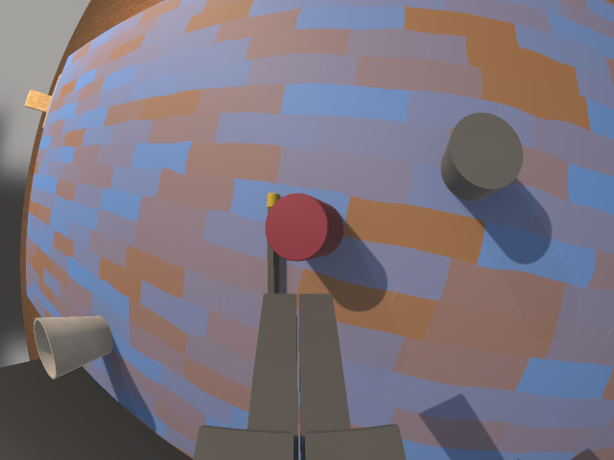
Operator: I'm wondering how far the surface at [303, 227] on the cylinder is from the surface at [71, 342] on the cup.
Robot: approx 31.2cm
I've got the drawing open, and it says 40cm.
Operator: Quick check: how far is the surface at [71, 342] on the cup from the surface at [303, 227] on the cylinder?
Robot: Straight line: 40cm.
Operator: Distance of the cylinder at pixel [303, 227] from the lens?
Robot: 21.6cm.
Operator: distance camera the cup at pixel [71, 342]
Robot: 30.3cm.
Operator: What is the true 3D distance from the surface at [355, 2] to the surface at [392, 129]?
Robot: It comes to 17.9cm.
